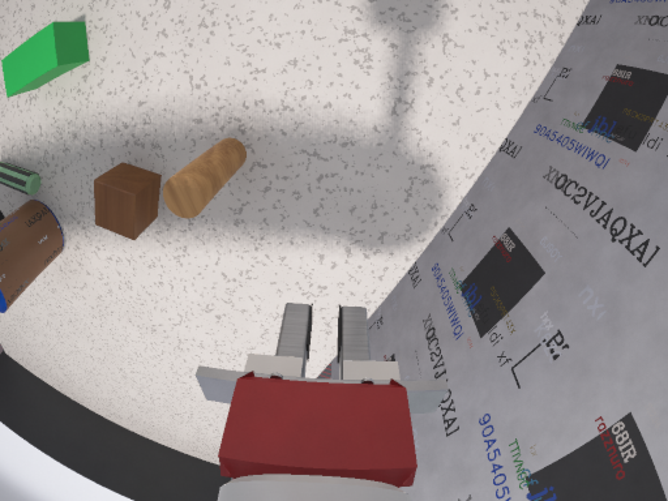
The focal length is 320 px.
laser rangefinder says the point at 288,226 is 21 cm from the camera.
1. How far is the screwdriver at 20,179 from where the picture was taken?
17 cm
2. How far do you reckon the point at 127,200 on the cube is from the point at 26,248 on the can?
13 cm
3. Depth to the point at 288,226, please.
21 cm
